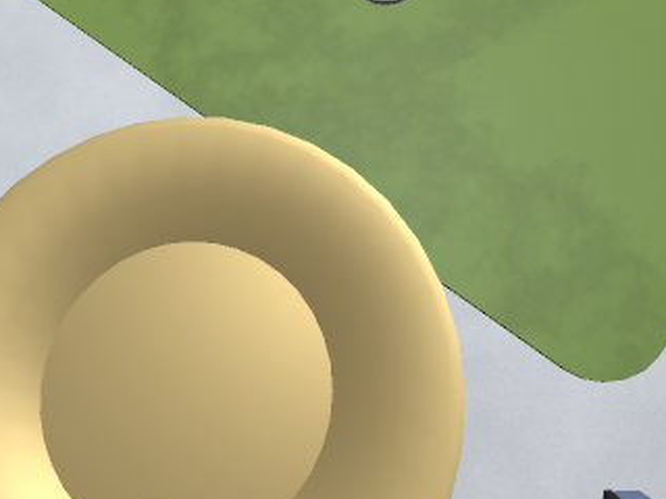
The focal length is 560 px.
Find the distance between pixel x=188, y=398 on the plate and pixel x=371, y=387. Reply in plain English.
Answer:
About 2 inches.
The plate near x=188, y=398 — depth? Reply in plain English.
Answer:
6 inches from the camera.
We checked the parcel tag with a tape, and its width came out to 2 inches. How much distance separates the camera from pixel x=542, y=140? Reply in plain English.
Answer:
Somewhere near 6 inches.
